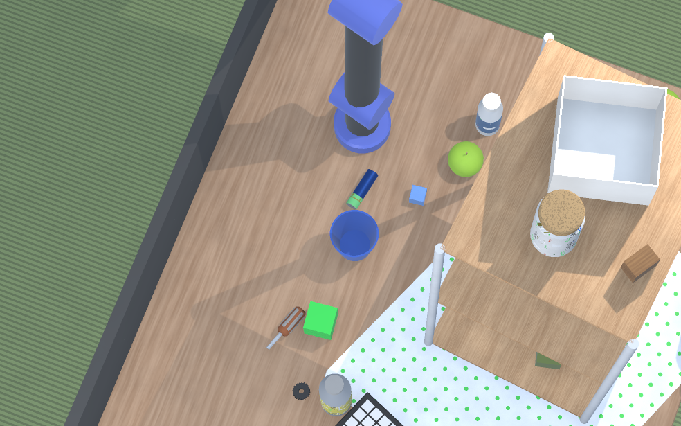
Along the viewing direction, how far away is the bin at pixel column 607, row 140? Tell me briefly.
2.55 meters, roughly.
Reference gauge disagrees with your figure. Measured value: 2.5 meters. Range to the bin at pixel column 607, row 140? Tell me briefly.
2.5 meters, as you mentioned.
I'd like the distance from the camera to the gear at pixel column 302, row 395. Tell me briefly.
That's 3.03 meters.
